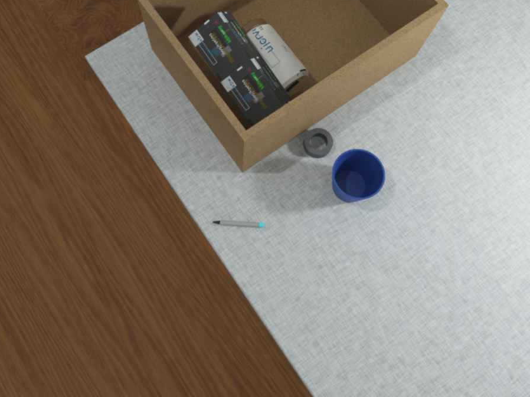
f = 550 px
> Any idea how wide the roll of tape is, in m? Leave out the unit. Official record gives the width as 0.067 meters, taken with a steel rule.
0.067
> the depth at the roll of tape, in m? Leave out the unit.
1.298
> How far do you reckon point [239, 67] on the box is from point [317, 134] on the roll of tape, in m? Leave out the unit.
0.262
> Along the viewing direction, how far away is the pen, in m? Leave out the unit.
1.246
